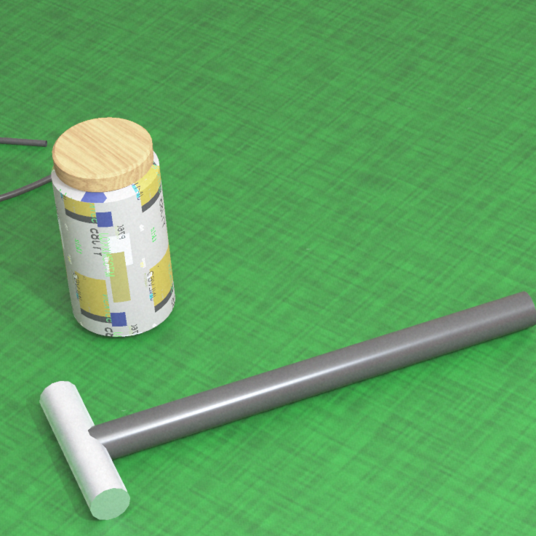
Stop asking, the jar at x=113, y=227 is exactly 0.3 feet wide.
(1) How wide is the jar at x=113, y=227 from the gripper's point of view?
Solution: 0.3 feet
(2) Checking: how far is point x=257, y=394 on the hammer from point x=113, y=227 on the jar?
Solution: I get 0.6 feet.
